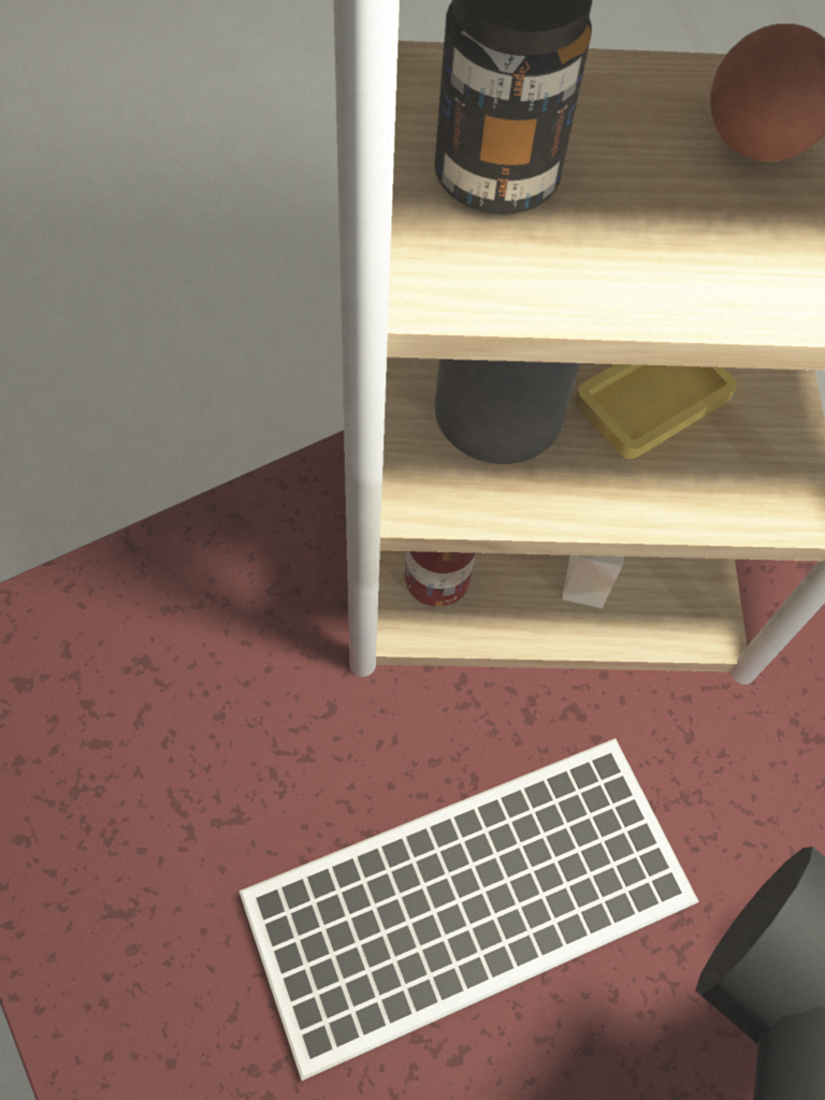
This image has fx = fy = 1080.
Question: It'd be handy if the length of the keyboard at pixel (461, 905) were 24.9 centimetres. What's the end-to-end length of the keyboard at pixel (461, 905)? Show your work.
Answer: Depth ≈ 76.7 cm
Endpoints: (271, 986), (654, 813)
Apparent size = √((654 − 271)² + (986 − 813)²) = 420 px
Real size = depth × apparent size ÷ focal length = 76.7 × 420 ÷ 1080 = 29.8 cm
